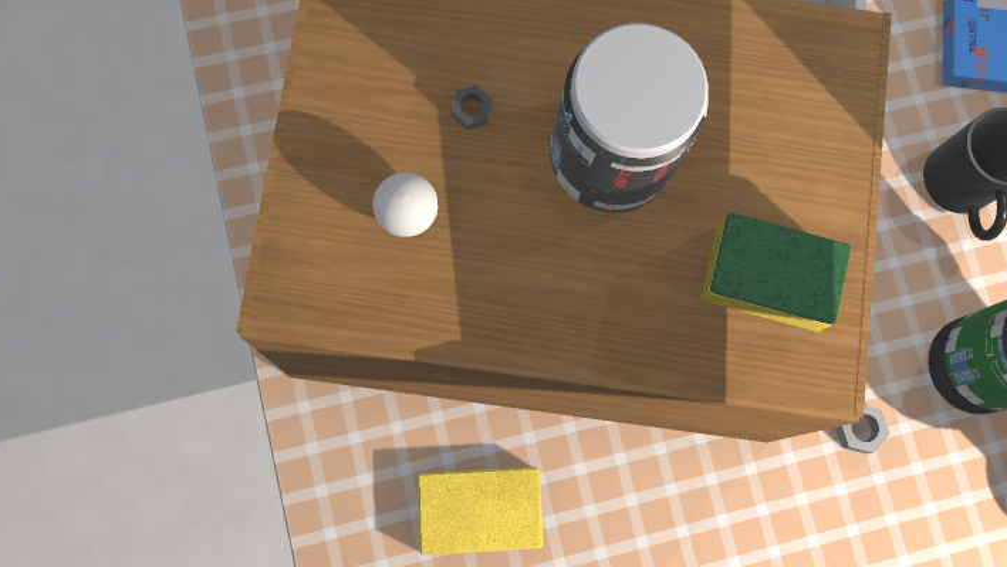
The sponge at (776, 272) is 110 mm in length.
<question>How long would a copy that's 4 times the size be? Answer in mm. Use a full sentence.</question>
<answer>Going by the figure you gave, it's 440 mm.</answer>
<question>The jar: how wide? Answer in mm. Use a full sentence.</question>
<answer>For the jar, the width is 104 mm.</answer>
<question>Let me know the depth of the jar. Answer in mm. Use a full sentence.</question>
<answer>Measured from the camera, the jar is 892 mm away.</answer>
